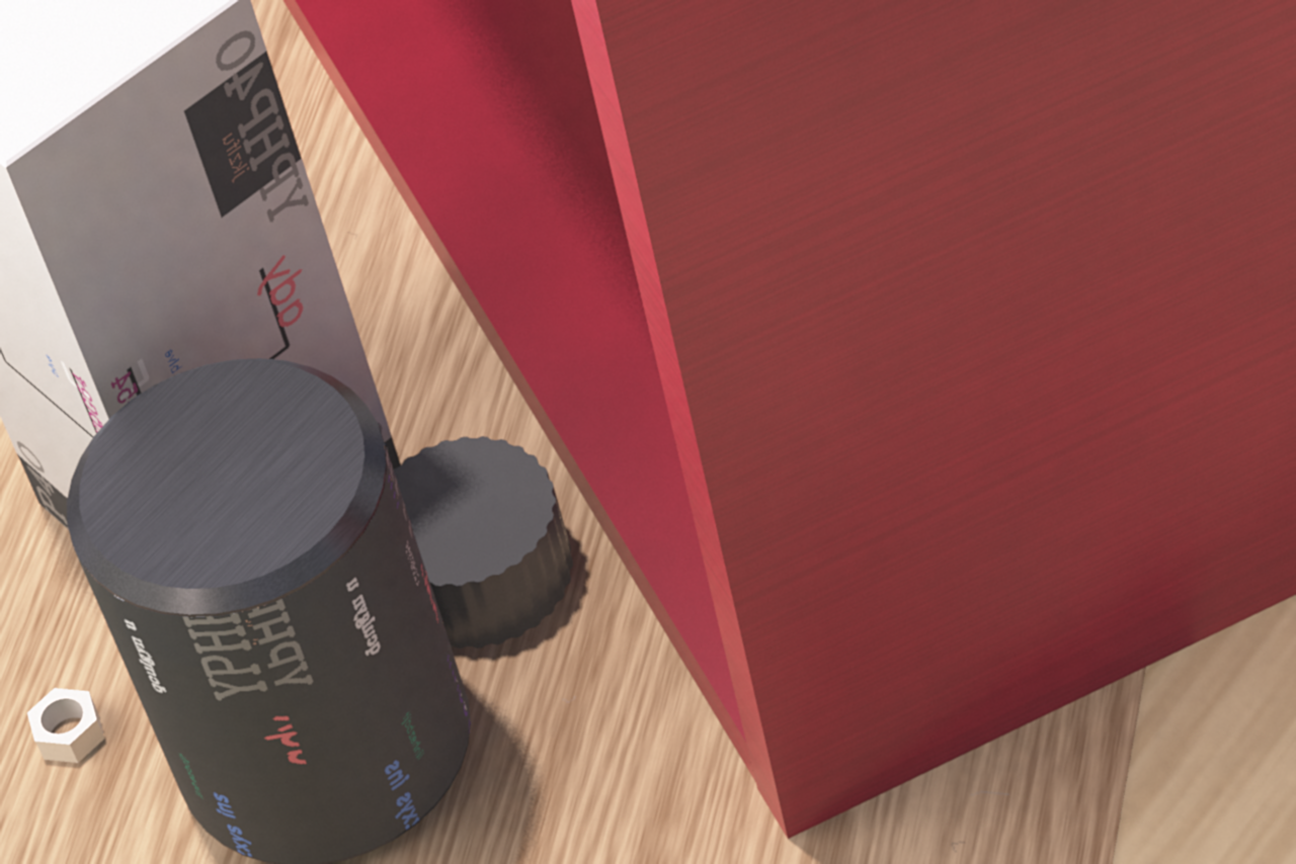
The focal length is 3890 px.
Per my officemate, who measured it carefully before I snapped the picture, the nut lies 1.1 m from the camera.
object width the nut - 0.02 m
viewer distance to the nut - 1.1 m
